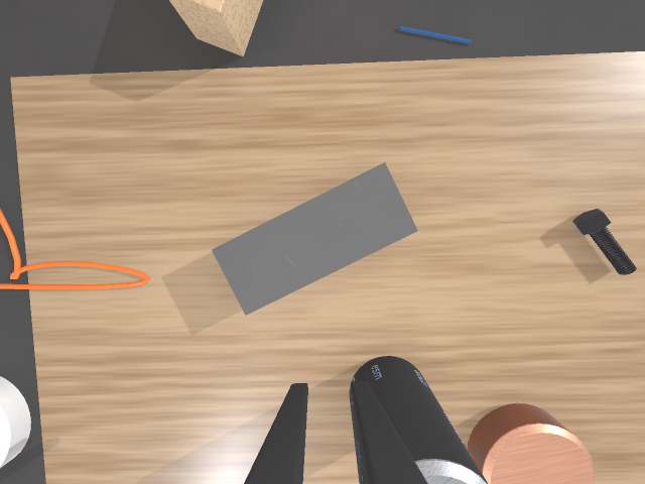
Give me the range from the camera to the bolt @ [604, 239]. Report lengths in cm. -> ~23.8 centimetres
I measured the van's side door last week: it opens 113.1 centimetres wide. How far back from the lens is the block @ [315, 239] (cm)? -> ~22.2 centimetres
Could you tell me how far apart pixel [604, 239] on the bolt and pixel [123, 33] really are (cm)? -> ~42.1 centimetres
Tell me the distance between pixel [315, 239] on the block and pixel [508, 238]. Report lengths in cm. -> ~16.3 centimetres
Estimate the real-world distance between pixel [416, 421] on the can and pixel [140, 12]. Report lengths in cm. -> ~36.2 centimetres
